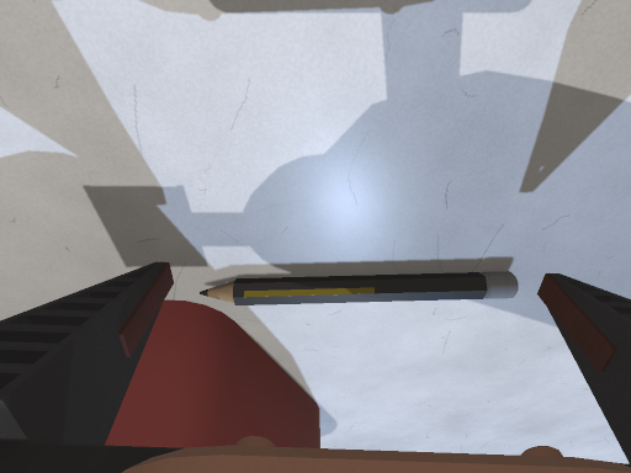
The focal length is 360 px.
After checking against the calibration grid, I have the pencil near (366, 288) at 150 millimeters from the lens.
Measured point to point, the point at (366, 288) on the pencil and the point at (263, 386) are 84 millimeters apart.
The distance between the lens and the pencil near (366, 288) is 150 millimeters.
